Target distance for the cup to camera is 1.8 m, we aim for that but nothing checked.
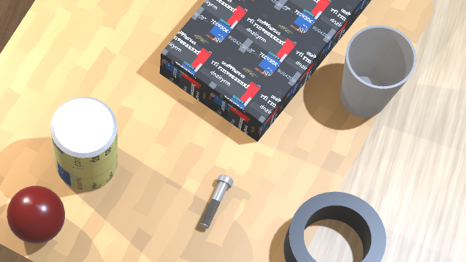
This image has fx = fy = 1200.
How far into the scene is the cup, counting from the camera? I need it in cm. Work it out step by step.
Physical span ≈ 11.2 cm
Edges: (342, 103), (401, 32)
Span in pixels = √((401 − 342)² + (103 − 32)²) = 92 px
Depth = focal length × physical span / span in pixels = 1200 × 11.2 / 92 = 146.1 cm
